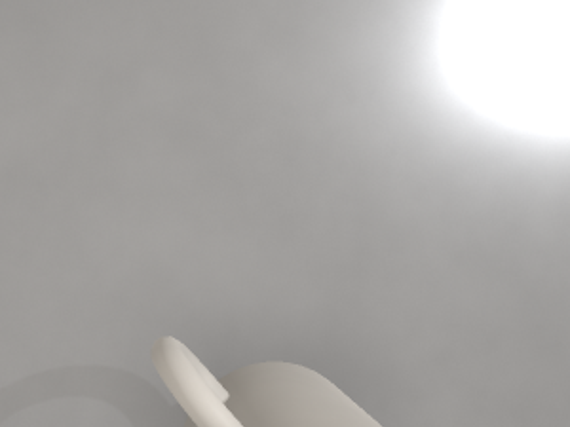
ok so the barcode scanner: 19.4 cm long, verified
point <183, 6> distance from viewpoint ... 26.2 cm
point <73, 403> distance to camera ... 25.7 cm
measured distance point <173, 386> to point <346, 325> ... 10 cm
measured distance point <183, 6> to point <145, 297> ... 11.5 cm
